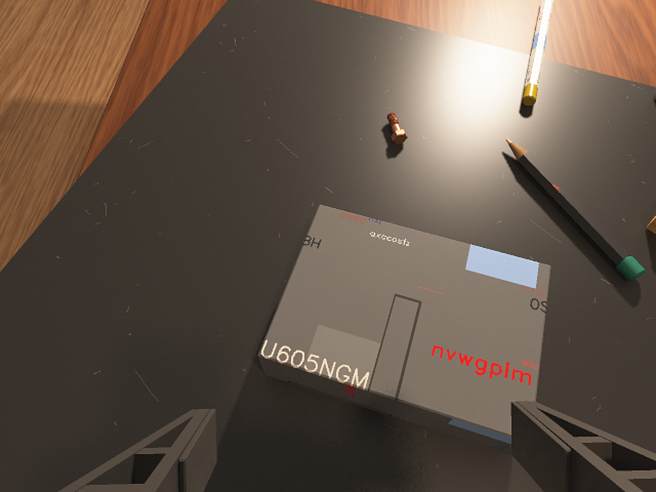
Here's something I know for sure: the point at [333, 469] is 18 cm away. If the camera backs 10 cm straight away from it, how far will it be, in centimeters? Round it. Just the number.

28

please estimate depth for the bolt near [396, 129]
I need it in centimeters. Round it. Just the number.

26

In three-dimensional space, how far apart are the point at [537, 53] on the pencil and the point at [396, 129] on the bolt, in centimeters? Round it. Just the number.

10

